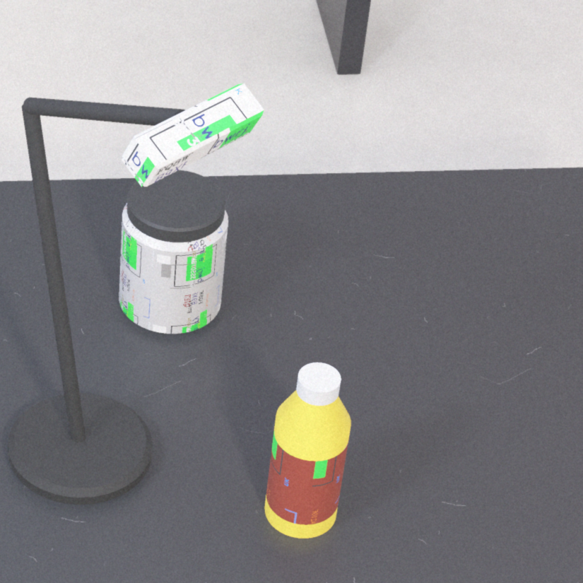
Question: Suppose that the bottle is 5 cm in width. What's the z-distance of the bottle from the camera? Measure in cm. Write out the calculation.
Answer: Physical size = 5.0 cm, as given
Endpoints: (272, 444), (345, 455)
Size in the image = √((345 - 272)² + (455 - 444)²) = 74 px
Focal length ≈ 1860 px
Distance from the camera = focal length × physical size / size in the image = 1860 × 5.0 / 74 = 125.7 cm
